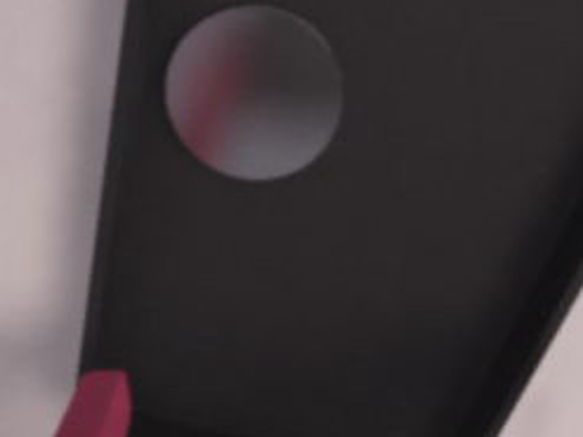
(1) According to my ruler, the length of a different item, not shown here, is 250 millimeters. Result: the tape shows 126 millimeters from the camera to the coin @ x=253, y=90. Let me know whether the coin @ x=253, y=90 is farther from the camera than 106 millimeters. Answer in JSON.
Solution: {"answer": true}
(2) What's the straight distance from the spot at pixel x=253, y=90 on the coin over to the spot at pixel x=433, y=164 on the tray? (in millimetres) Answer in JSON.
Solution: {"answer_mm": 34}
